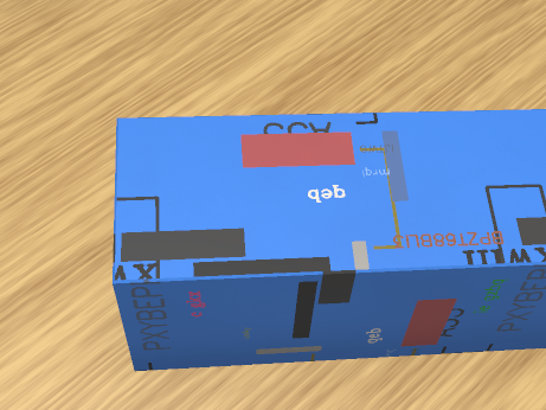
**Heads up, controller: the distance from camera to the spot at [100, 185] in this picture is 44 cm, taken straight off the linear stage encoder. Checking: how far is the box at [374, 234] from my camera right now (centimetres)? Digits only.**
34

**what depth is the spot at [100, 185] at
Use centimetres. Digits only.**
44

